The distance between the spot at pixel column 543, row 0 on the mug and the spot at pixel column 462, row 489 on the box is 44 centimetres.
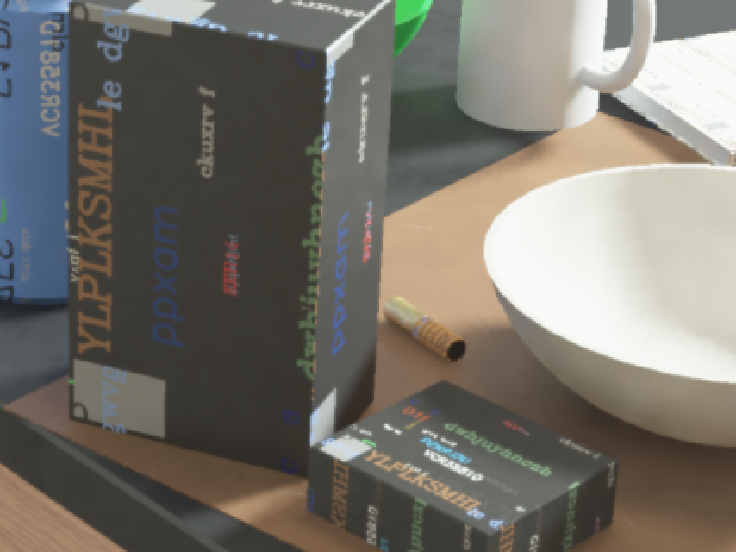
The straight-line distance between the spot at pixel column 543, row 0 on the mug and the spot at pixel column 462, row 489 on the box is 44 centimetres.
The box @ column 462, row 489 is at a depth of 106.1 centimetres.
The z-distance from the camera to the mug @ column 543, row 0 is 143.2 centimetres.
